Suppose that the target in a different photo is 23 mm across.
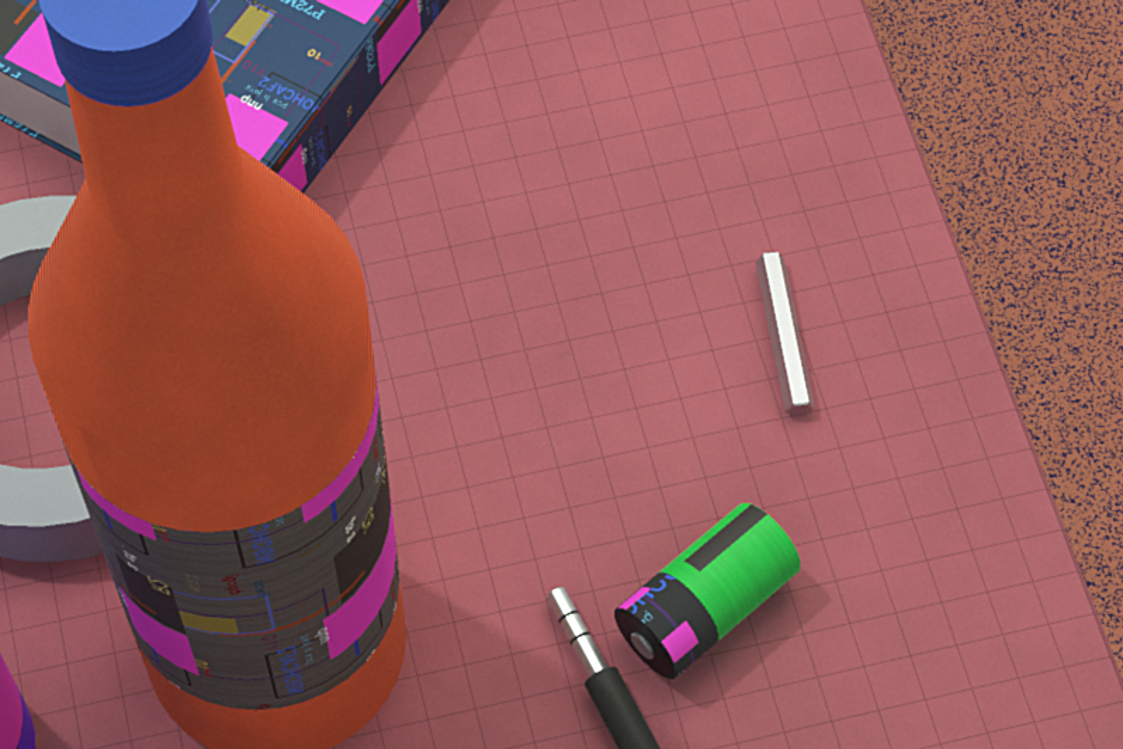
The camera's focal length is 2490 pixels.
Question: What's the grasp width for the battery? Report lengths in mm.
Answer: 25 mm

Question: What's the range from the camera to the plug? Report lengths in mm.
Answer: 702 mm

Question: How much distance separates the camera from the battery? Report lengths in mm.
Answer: 700 mm

